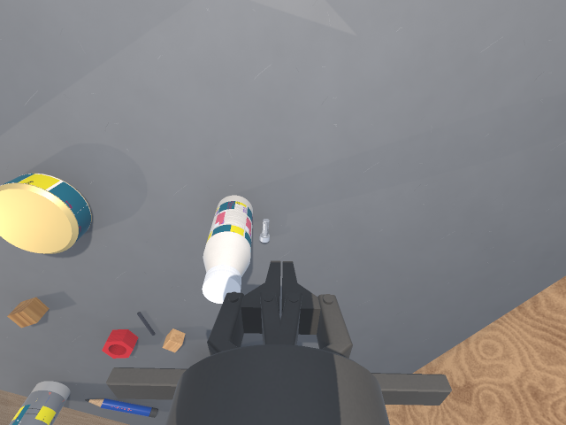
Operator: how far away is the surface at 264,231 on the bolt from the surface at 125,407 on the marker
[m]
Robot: 0.447 m
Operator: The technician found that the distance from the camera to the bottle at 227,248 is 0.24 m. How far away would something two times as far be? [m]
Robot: 0.48 m
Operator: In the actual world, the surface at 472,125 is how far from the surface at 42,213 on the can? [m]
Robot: 0.458 m
